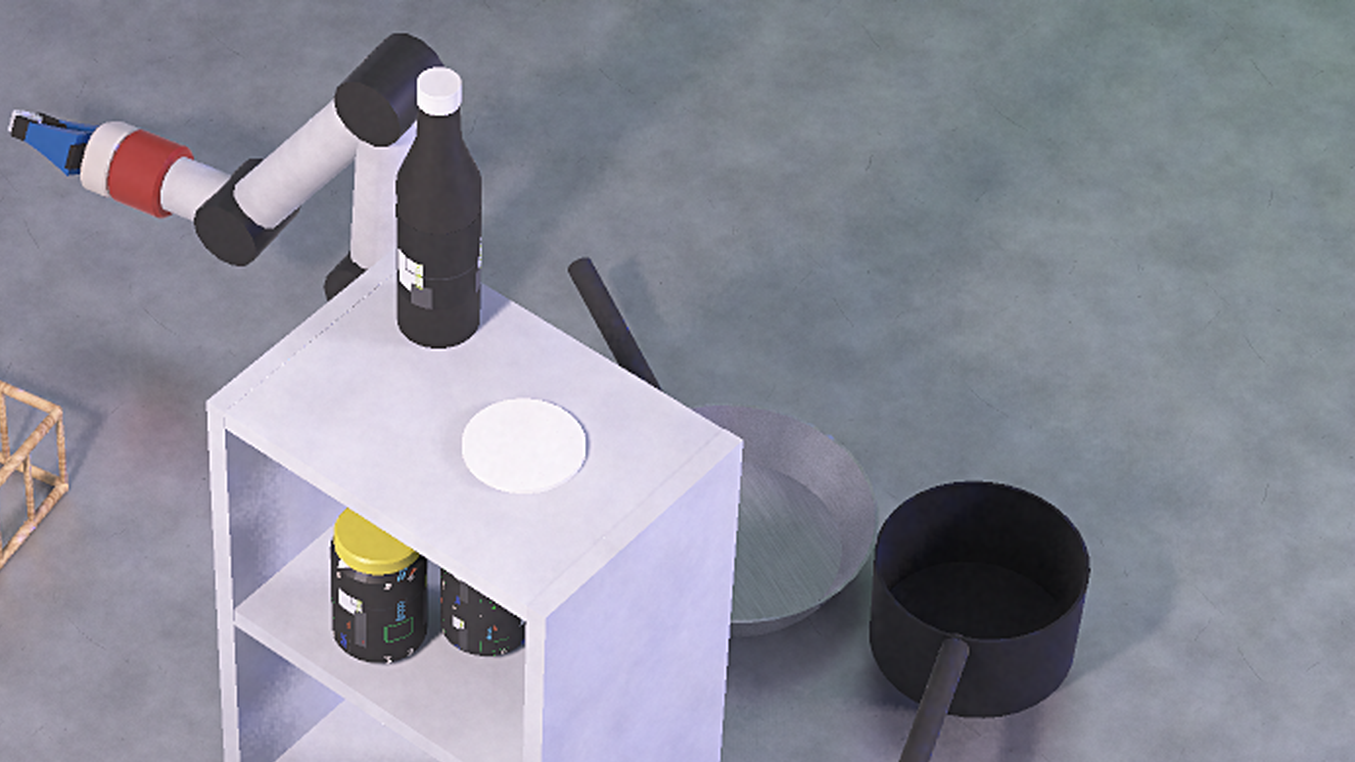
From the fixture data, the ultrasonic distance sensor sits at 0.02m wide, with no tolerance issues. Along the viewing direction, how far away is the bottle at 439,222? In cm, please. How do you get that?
True size ≈ 5.9 cm
Endpoints: (396, 207), (480, 207)
Apparent size = 480 - 396 = 84 px
Focal length ≈ 4740 px
Distance = focal length × true size / apparent size = 4740 × 5.9 / 84 = 332.9 cm
